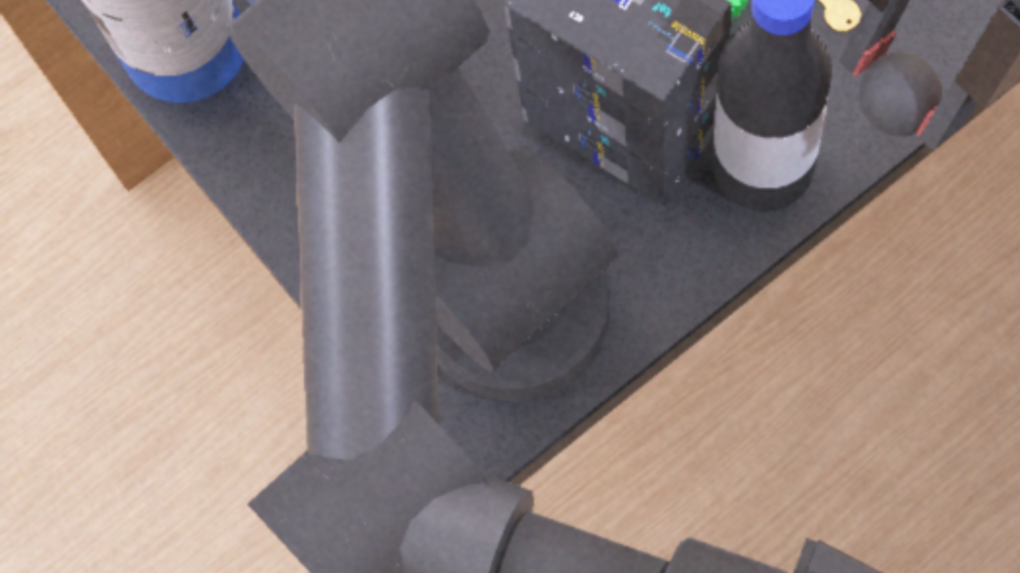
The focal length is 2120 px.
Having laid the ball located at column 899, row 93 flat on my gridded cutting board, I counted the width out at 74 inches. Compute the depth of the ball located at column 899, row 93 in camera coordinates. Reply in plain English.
Approximately 41.5 inches.
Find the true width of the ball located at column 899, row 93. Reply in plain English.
I think there's been a mix-up: it looks like 1.5 inches, not 74 inches.
